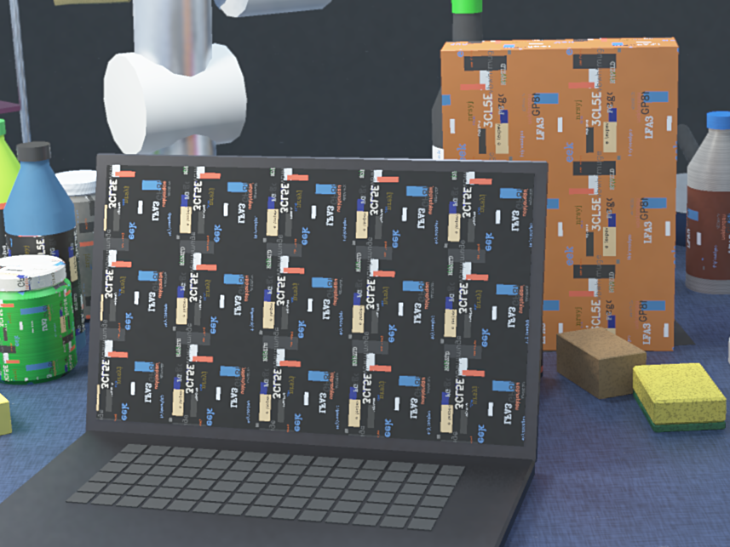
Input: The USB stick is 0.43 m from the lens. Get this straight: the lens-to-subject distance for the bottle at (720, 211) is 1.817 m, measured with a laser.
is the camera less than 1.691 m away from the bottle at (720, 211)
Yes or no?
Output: no
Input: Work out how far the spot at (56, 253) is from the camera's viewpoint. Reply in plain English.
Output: The spot at (56, 253) sits 1.683 m from the camera.
